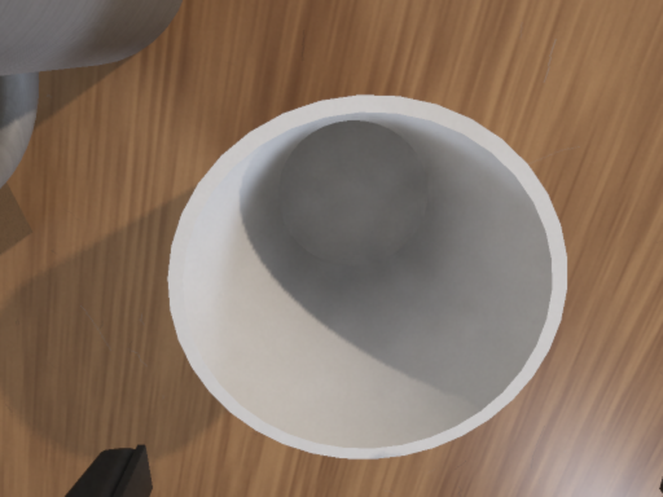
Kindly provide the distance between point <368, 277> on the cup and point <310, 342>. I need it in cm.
4.2
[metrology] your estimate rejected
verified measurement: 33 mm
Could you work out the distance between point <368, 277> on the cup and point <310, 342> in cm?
3.3
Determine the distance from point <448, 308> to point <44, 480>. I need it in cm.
15.1
